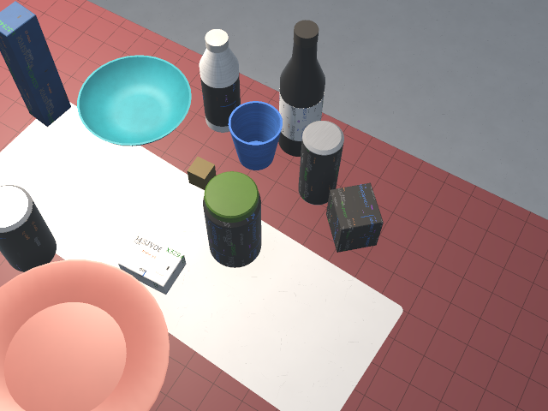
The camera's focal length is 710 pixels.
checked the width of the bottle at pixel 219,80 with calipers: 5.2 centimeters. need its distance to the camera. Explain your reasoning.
True span = 5.2 cm (as stated)
Edge pixels: (201, 82), (239, 79)
Span in pixels = sqrt((239 - 201)**2 + (82 - 79)**2) = 38 px
Distance = focal length * true span / span in pixels = 710 * 5.2 / 38 = 97.2 cm
